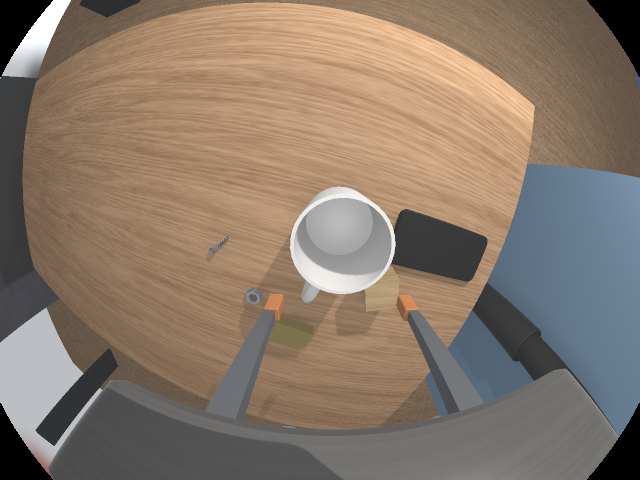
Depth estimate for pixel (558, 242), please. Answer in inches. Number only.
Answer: 11.7
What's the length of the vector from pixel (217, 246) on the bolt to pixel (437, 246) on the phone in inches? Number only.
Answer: 10.9
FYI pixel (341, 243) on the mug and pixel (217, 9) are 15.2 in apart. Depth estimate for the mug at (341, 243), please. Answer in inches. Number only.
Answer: 10.2
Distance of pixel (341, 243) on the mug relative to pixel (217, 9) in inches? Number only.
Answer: 15.2
